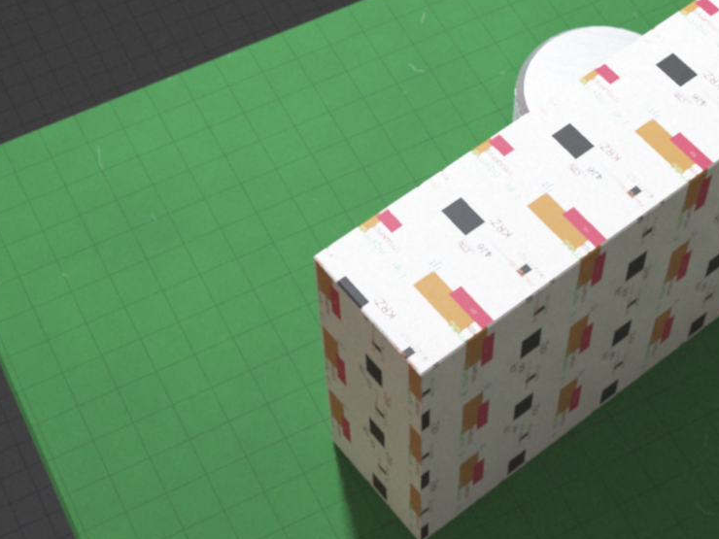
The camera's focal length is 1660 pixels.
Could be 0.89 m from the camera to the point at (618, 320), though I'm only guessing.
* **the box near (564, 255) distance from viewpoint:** 0.606 m
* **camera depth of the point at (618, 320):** 0.68 m
